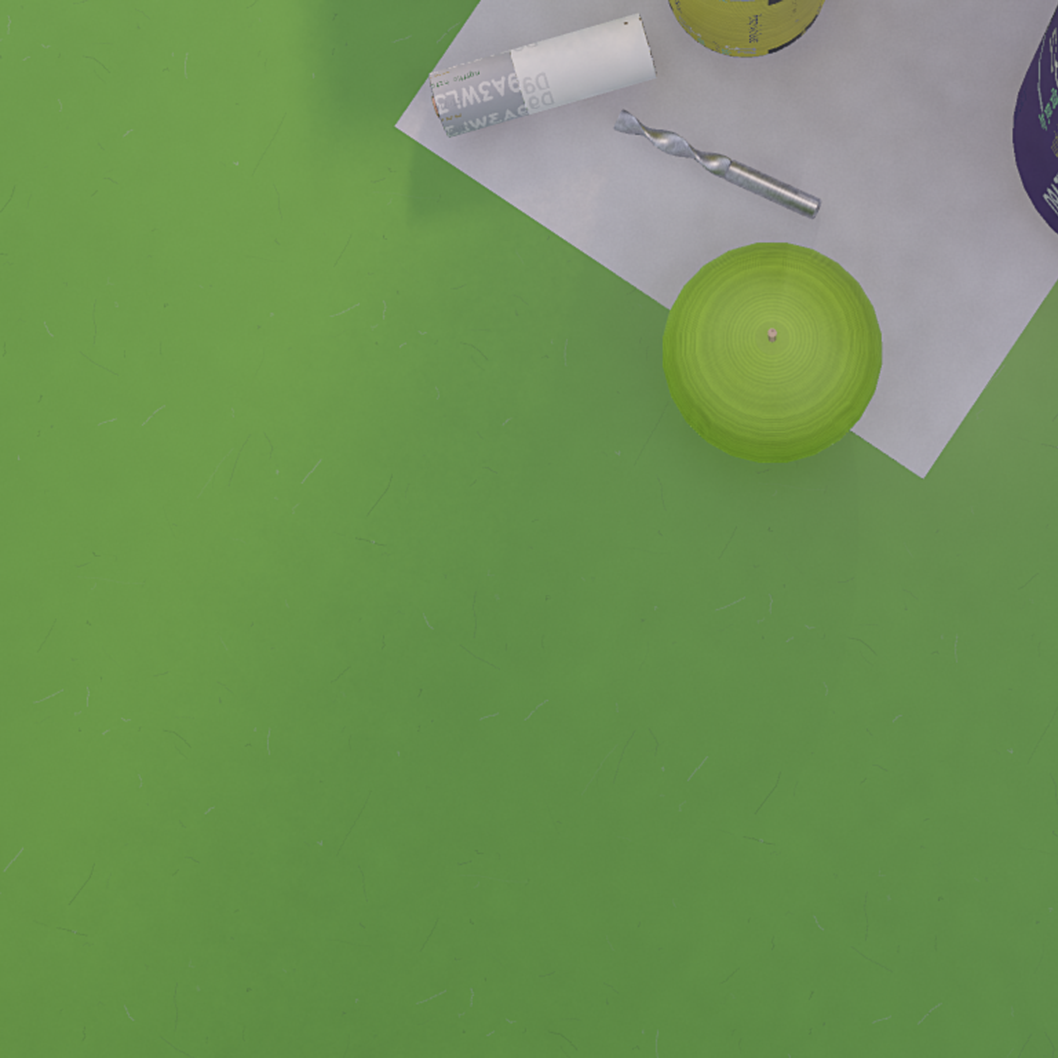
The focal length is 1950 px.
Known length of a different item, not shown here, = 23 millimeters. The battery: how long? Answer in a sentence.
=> The overall length of the battery works out to 70 millimeters.
